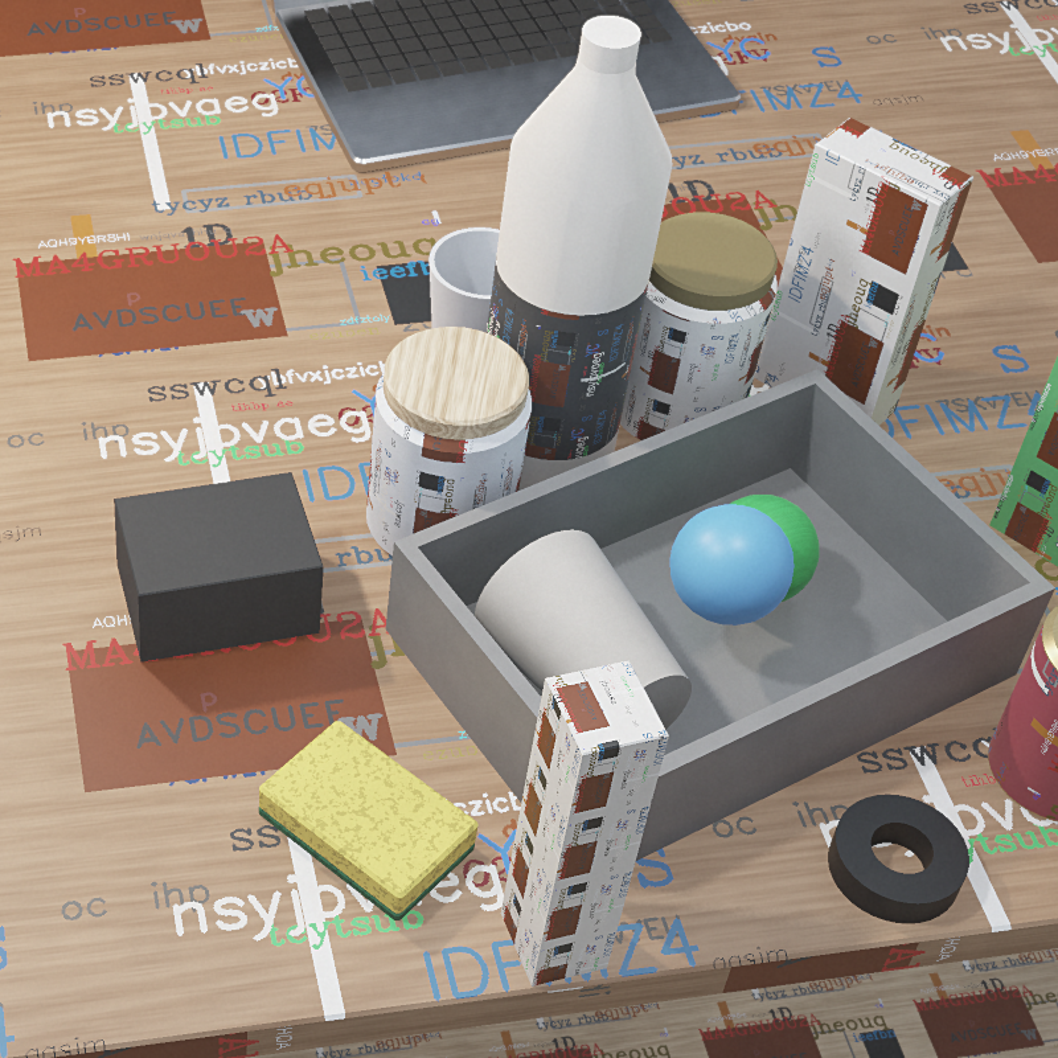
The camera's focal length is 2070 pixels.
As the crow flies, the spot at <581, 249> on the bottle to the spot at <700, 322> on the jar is 13.2 cm.
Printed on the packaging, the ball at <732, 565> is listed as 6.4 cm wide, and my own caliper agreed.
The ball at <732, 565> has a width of 6.4 cm.
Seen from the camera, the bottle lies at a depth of 112.3 cm.
